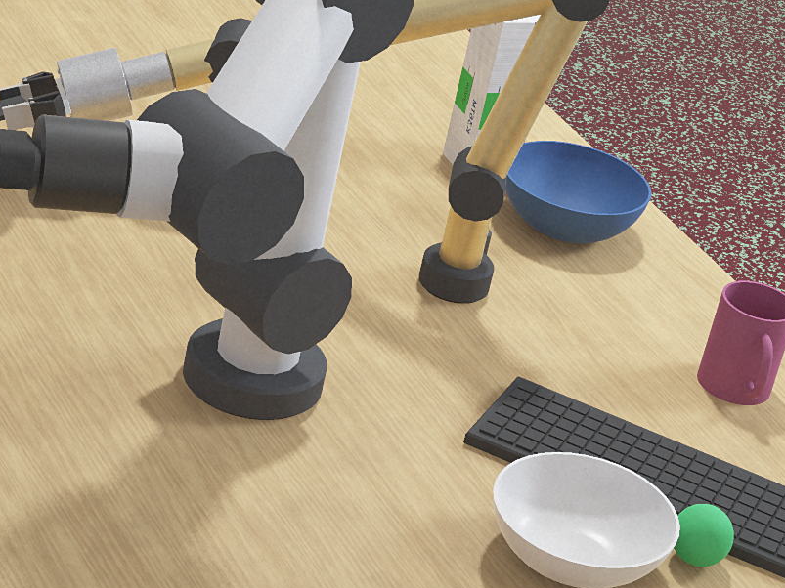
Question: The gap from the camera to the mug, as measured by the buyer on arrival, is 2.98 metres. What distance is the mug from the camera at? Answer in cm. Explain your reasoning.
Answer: Distance ≈ 298.0 cm, as given
Answer: 298.0 cm
